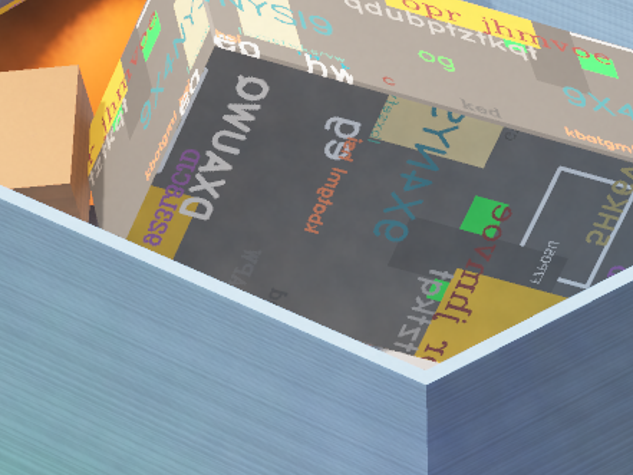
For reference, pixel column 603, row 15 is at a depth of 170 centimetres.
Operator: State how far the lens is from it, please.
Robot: 170 centimetres
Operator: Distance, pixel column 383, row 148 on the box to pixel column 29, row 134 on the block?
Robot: 10 centimetres
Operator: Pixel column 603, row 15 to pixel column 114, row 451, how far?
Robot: 26 centimetres
